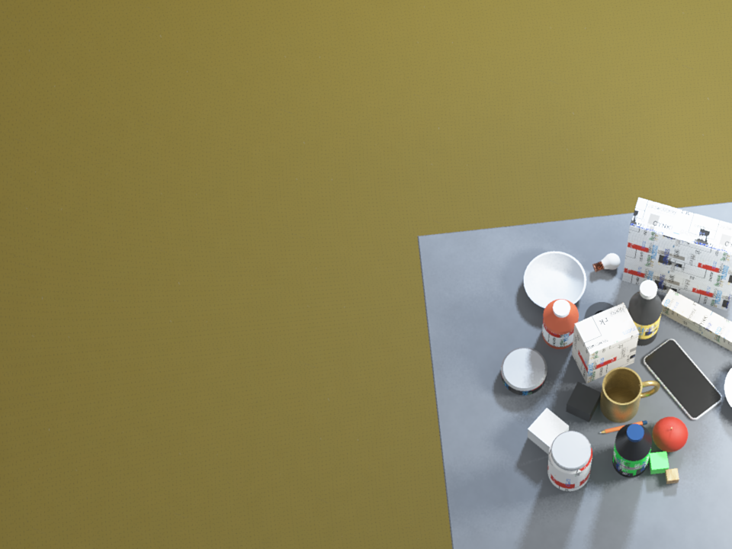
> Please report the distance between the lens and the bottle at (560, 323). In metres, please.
4.39 meters
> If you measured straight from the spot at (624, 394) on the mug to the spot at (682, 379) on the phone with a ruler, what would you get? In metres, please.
0.11 meters
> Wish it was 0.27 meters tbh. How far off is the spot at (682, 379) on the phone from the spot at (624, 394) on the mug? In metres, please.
0.11 meters
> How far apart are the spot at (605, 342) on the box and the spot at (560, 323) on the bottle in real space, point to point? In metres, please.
0.11 meters
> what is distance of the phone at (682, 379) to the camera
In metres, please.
4.45 meters
